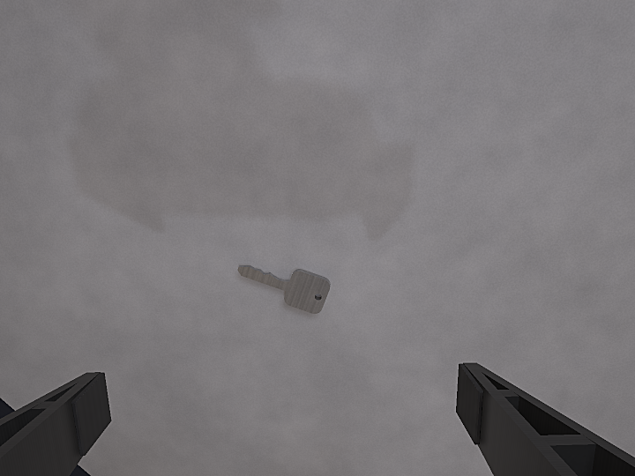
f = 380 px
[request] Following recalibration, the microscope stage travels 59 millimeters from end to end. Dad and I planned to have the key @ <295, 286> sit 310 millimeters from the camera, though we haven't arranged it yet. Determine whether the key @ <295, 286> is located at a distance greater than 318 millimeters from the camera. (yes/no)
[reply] no
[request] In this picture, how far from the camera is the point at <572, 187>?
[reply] 189 millimeters
